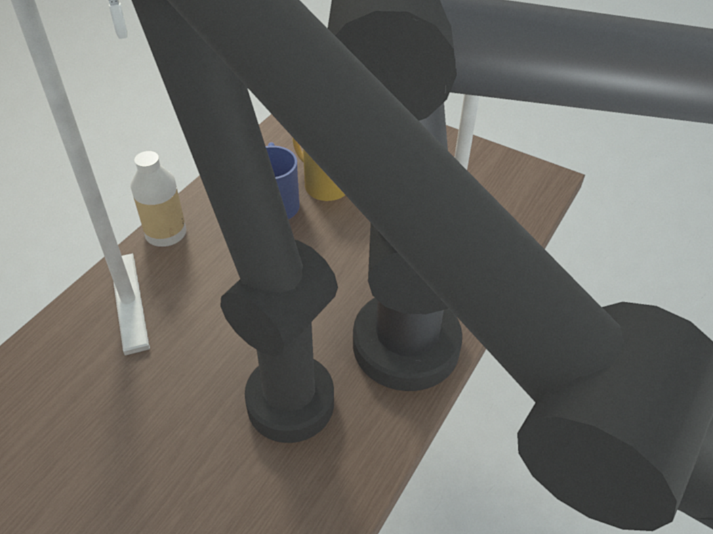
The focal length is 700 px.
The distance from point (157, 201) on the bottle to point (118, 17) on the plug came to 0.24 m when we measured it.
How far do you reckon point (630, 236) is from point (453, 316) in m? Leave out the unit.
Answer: 1
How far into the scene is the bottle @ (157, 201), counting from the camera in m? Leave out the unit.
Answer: 0.686
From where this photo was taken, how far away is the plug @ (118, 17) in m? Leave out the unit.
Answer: 0.473
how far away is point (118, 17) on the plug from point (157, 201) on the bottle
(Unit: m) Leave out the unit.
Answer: 0.24
